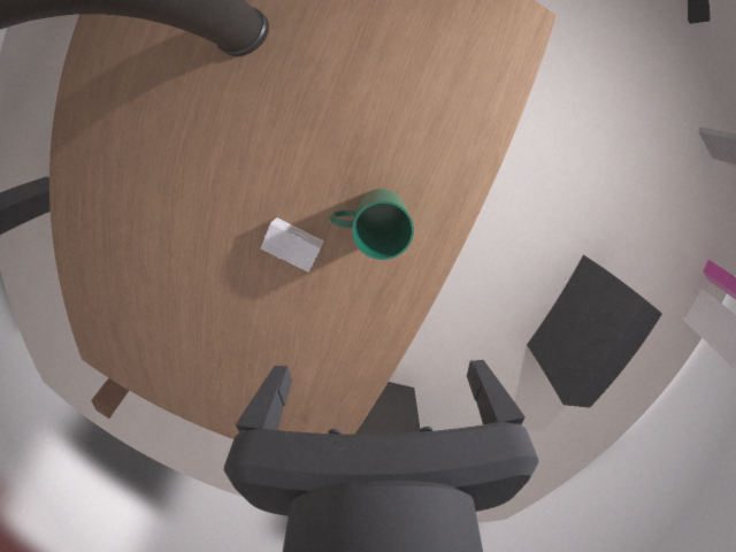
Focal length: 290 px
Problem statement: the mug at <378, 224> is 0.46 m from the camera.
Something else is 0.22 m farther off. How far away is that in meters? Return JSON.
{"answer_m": 0.68}
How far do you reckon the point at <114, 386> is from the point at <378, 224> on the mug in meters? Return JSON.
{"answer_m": 2.509}
